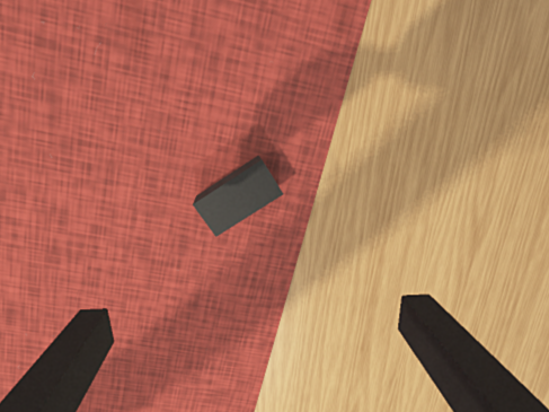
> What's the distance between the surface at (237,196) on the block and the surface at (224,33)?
Going straight from the surface at (237,196) on the block to the surface at (224,33) covers 9.6 cm.
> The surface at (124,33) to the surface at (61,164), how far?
From the surface at (124,33) to the surface at (61,164) it is 8.8 cm.
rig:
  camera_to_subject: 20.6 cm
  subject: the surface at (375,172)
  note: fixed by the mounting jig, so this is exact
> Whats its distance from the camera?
Relative to the camera, the surface at (375,172) sits at a depth of 20.6 cm.
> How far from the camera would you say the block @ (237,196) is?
In camera coordinates, the block @ (237,196) has a depth of 17.5 cm.
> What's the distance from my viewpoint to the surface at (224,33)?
Seen from the camera, the surface at (224,33) lies at a depth of 17 cm.
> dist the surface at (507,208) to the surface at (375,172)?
Measured in 3D, the distance from the surface at (507,208) to the surface at (375,172) is 9.7 cm.
